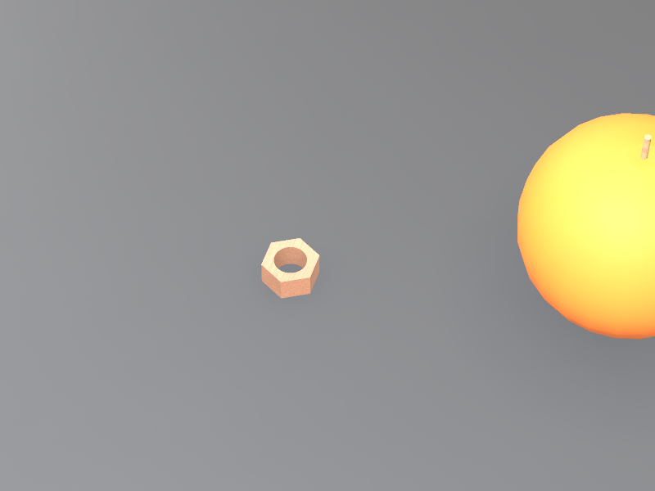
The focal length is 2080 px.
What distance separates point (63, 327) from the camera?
Around 77 centimetres.
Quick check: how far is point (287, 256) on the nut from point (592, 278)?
Looks like 12.5 centimetres.
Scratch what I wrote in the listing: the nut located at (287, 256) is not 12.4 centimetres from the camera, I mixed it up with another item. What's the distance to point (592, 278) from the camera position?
Point (592, 278) sits about 72.1 centimetres away.
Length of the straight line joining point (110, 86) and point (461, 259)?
Approximately 16.6 centimetres.
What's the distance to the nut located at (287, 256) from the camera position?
Its depth is about 78.6 centimetres.
